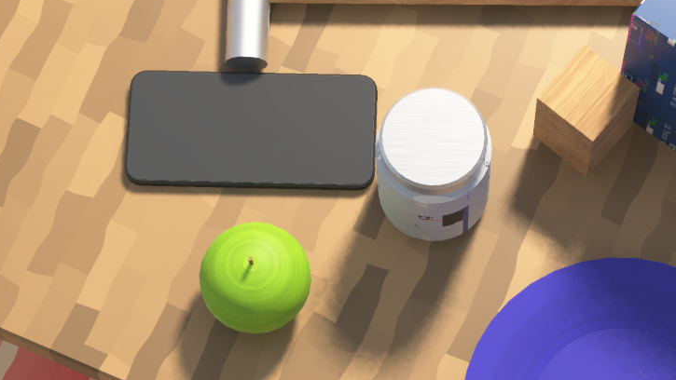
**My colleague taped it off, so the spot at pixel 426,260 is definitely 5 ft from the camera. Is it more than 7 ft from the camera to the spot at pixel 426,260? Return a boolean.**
false

